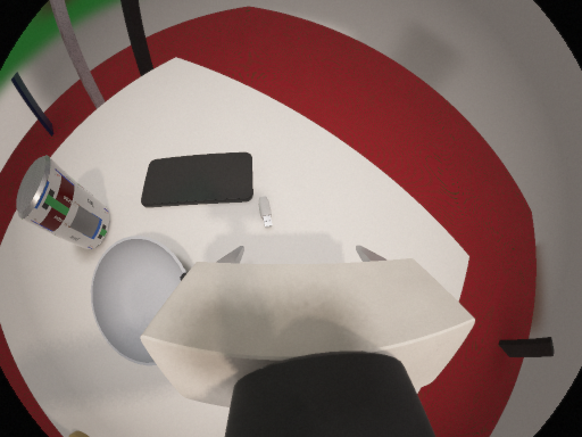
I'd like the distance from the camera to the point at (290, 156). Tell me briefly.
About 26.4 centimeters from the camera.
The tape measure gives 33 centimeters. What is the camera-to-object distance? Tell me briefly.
You said it's 33 centimeters.
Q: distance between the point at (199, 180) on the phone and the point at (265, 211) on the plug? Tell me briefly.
It comes to 11.1 centimeters.
